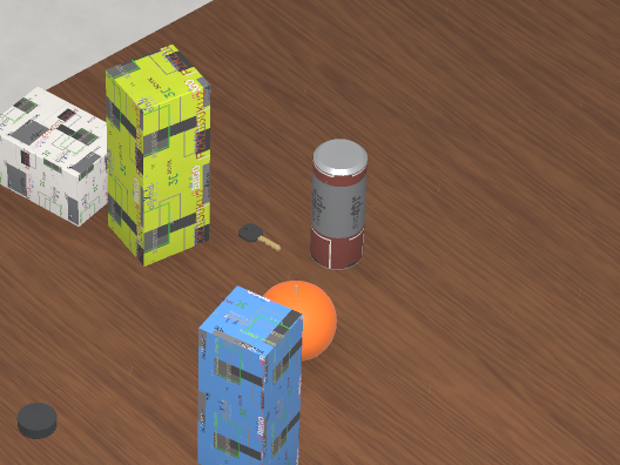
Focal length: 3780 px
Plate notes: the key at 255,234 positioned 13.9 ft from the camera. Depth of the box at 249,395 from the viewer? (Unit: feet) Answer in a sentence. That's 12.6 ft.
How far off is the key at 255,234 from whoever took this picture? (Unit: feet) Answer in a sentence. The depth is 13.9 ft.
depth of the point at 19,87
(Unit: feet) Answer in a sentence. That's 19.6 ft.
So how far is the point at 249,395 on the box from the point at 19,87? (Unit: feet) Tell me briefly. 7.3 ft
